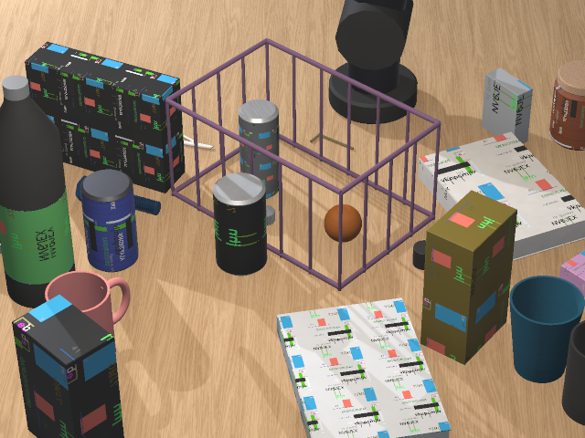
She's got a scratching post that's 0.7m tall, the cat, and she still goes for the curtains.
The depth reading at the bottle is 2m.
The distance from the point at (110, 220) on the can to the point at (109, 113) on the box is 0.2m.
